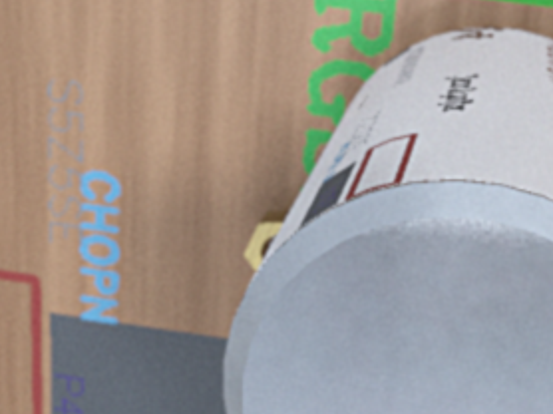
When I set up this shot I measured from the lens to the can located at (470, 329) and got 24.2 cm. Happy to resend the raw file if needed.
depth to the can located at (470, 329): 24.2 cm
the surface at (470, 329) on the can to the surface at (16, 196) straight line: 22.4 cm
